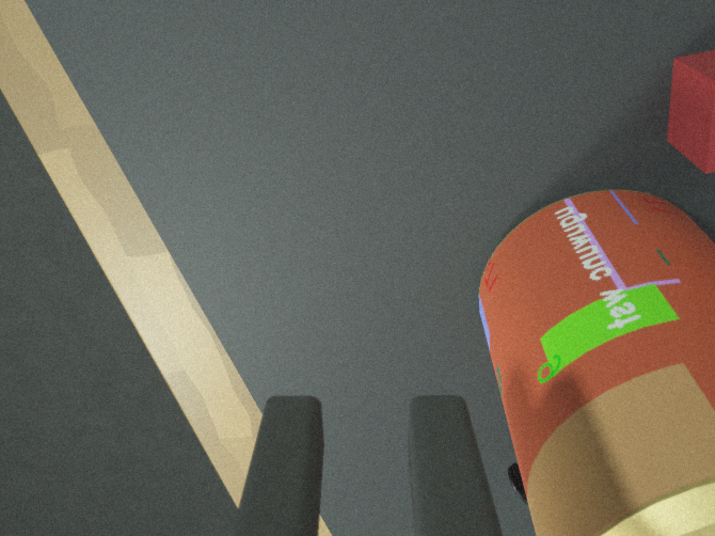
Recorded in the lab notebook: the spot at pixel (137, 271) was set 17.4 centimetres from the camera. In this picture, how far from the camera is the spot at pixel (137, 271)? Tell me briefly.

Depth: 17.4 centimetres.

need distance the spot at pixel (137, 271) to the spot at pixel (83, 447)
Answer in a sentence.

I get 134.5 centimetres.

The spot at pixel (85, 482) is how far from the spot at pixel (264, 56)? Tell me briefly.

150.9 centimetres

